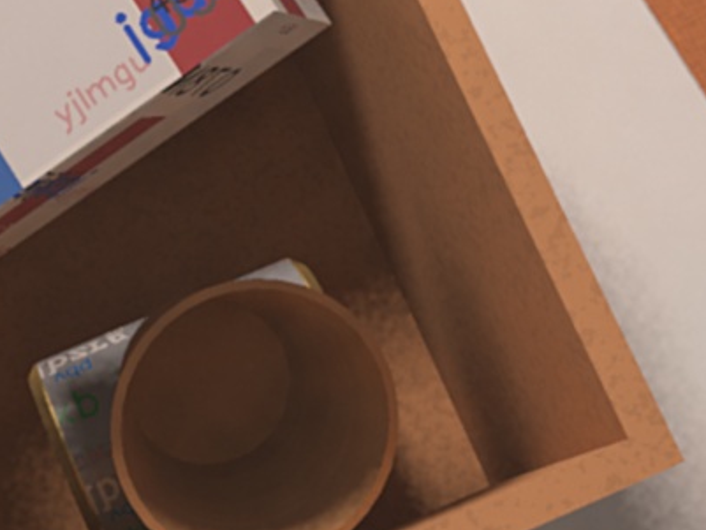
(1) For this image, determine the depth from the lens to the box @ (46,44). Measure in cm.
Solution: about 45.9 cm
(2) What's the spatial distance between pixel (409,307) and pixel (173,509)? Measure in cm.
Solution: about 17.6 cm
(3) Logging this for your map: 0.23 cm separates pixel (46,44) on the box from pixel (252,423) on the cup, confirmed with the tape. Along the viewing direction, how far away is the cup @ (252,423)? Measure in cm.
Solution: about 61.3 cm
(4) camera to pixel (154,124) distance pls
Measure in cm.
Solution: about 49 cm
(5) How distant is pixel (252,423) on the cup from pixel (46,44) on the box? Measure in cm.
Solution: I think there's been a mix-up: it looks like 19.7 cm, not 0.23 cm.
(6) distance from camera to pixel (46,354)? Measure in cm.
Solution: about 68.6 cm
